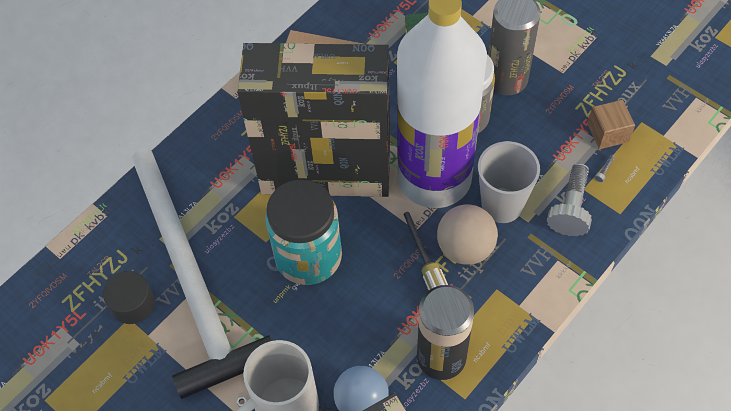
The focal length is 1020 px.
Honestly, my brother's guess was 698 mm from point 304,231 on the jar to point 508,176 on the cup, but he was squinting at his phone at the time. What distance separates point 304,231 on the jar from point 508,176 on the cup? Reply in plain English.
A string stretched from point 304,231 on the jar to point 508,176 on the cup would measure 267 mm.

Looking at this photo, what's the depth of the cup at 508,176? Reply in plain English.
The cup at 508,176 has a depth from the camera of 1176 mm.

